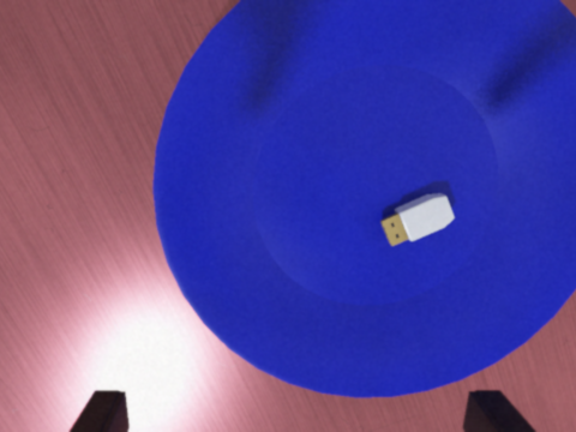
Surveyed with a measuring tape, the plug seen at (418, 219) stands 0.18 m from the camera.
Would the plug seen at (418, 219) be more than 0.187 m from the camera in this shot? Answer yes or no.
no

